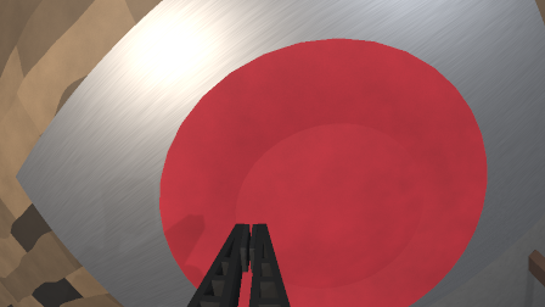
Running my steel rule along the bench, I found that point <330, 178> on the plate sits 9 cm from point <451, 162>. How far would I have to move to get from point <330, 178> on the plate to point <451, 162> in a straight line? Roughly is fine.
It comes to 9 cm.
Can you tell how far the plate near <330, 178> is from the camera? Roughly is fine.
Depth: 18 cm.
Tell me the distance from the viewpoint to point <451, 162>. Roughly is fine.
17 cm.
